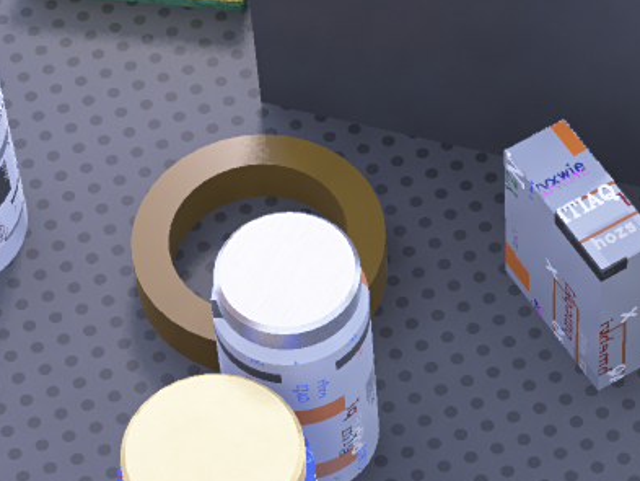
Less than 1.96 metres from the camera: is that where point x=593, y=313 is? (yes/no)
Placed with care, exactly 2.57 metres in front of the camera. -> No.
